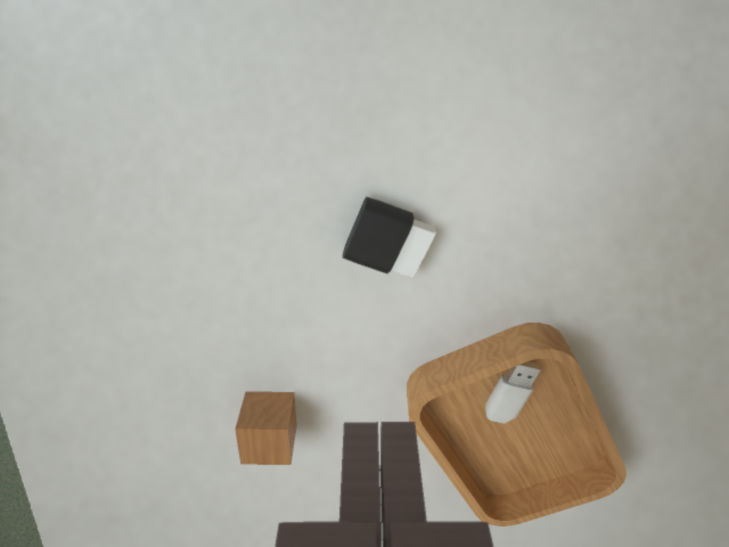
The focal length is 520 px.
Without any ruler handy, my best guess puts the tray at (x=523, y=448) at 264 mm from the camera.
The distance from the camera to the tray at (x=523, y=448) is 283 mm.
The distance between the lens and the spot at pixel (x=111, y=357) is 255 mm.
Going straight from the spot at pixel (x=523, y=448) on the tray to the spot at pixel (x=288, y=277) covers 161 mm.
